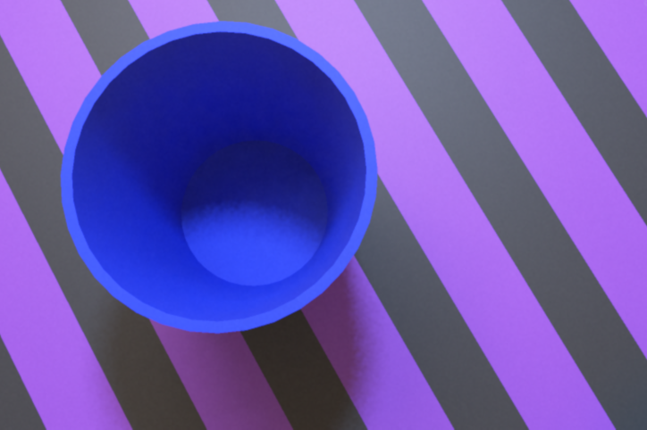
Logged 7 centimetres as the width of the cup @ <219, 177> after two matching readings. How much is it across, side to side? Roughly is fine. 7 centimetres, as you mentioned.
